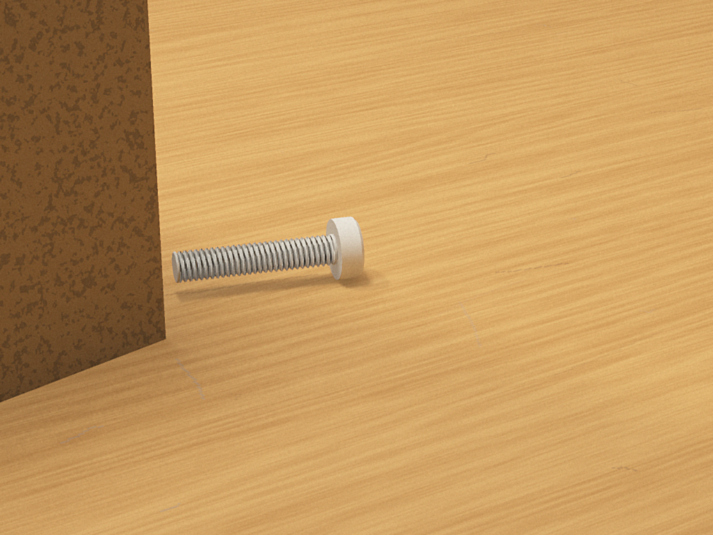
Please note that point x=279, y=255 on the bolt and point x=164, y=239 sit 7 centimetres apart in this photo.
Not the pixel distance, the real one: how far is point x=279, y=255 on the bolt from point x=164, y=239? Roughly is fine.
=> 7 centimetres
